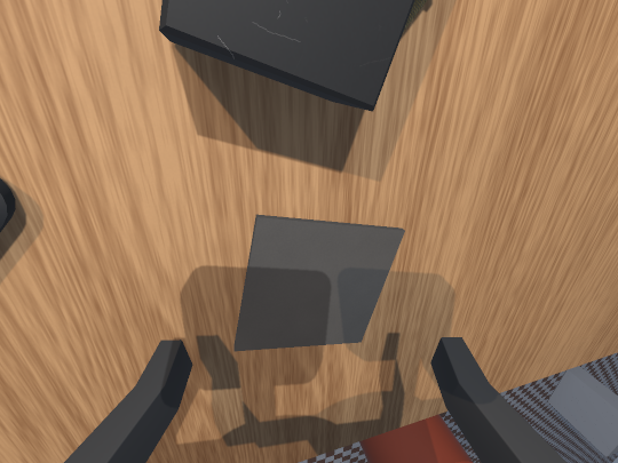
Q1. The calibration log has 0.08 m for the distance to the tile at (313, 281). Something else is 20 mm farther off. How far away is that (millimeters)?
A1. 100 mm

